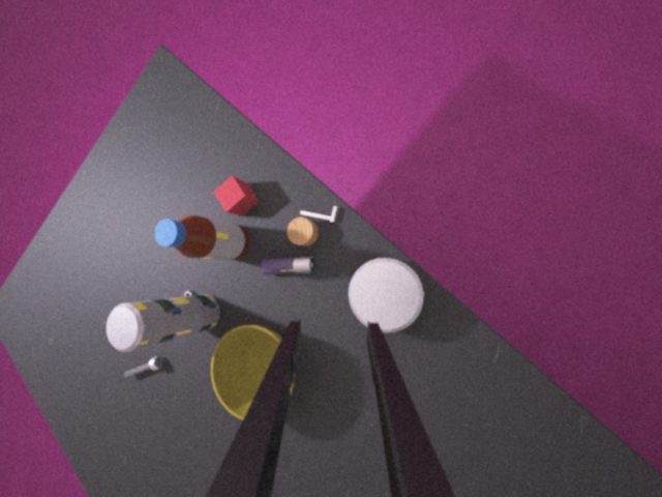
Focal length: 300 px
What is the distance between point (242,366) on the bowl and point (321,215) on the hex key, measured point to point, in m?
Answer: ~0.235 m
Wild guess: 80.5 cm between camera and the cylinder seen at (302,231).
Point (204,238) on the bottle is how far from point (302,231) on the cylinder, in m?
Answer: Roughly 0.118 m.
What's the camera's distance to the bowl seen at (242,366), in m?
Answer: 0.421 m from the camera.
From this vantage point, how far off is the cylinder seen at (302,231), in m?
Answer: Estimated at 0.393 m.
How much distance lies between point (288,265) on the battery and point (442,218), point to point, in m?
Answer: It's about 0.783 m.
